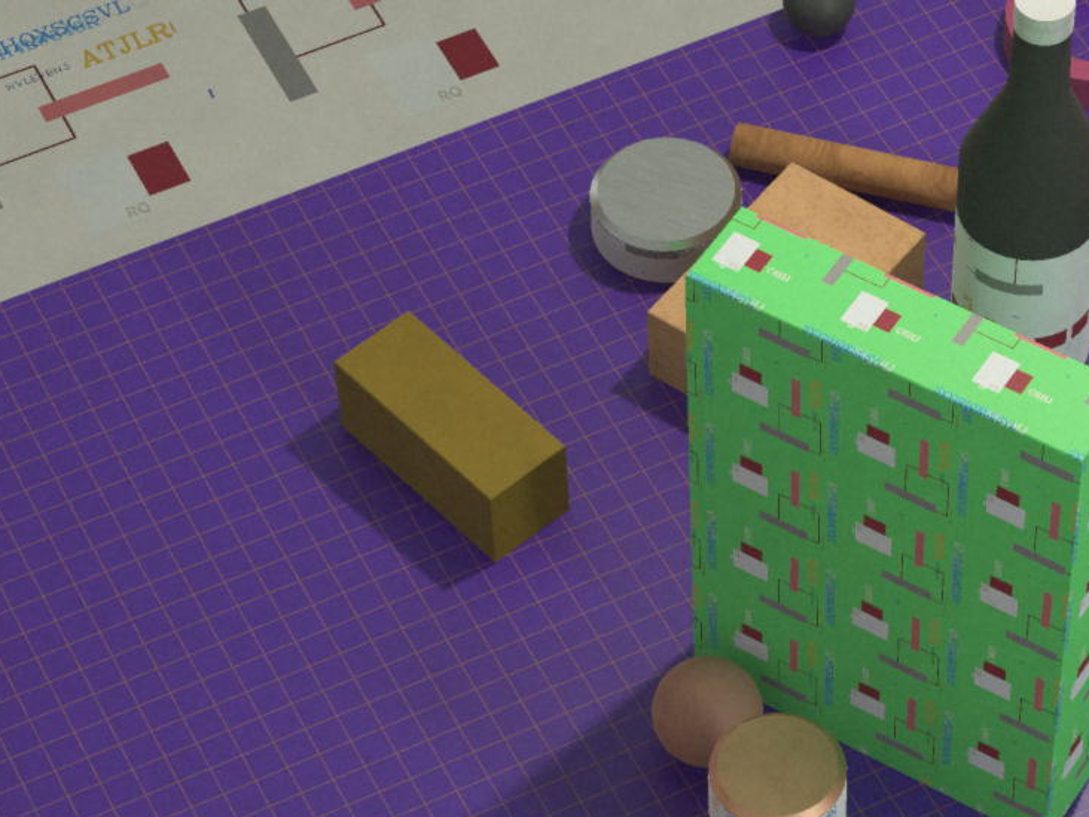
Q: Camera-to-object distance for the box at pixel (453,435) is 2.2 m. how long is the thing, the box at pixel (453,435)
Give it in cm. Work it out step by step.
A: Distance from the camera ≈ 220.0 cm (from the question)
Endpoints: (354, 347), (550, 522)
Size in pixels = √((550 − 354)² + (522 − 347)²) = 263 px
Focal length ≈ 4110 px
Physical size = distance from the camera × size in pixels ÷ focal length = 220.0 × 263 ÷ 4110 = 14.1 cm
